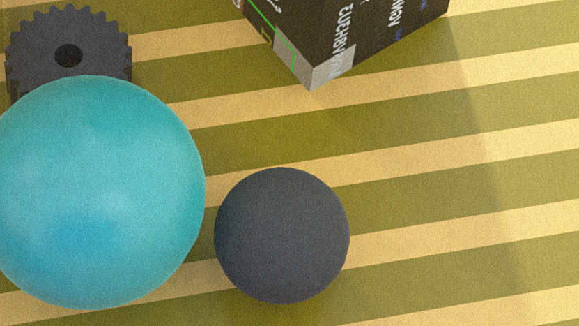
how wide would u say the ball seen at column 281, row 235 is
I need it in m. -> Approx. 0.039 m
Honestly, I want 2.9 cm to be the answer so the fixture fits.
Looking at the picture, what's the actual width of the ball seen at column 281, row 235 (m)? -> Approx. 0.039 m
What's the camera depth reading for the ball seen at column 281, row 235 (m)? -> Approx. 0.505 m
